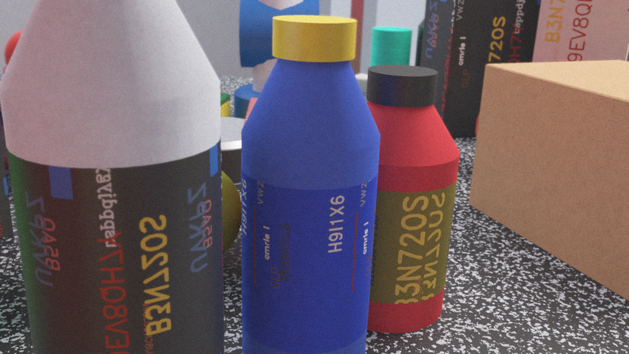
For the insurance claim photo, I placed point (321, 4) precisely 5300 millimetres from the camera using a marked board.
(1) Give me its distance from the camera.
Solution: 5300 millimetres.
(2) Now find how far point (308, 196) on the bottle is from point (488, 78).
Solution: 228 millimetres.
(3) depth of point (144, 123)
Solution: 163 millimetres.
